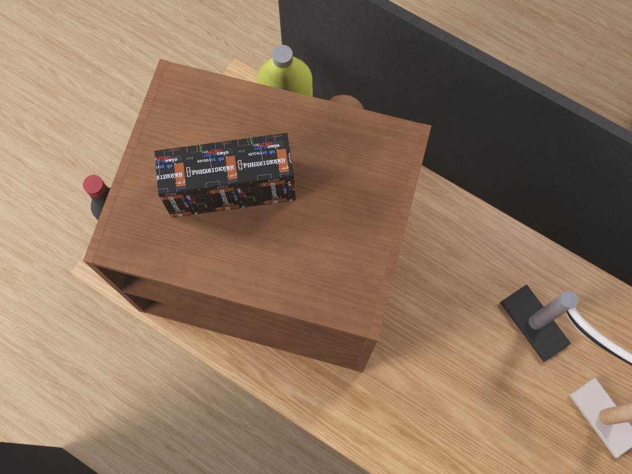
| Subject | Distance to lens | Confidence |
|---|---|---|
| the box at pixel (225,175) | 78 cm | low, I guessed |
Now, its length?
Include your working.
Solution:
Depth ≈ 93.1 cm
Endpoints: (157, 185), (292, 166)
Apparent span = √((292 - 157)² + (185 - 166)²) = 136 px
Focal length ≈ 750 px
Actual span = depth · apparent span / focal length = 93.1 · 136 / 750 = 16.9 cm
